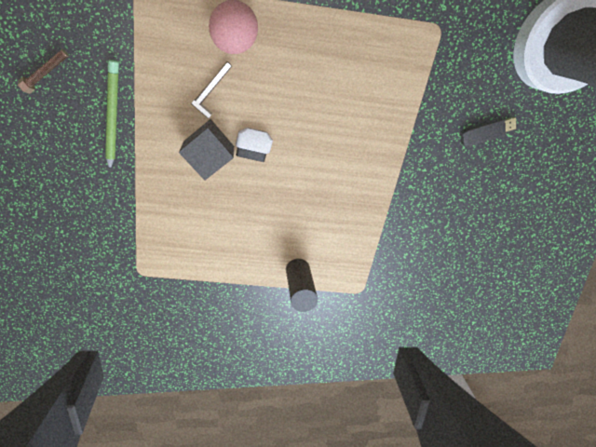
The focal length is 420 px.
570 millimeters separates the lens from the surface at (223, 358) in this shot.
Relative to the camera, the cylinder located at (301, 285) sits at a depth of 459 millimeters.
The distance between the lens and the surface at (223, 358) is 570 millimeters.
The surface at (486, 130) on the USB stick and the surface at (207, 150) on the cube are 285 millimeters apart.
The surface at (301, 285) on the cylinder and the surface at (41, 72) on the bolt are 331 millimeters apart.
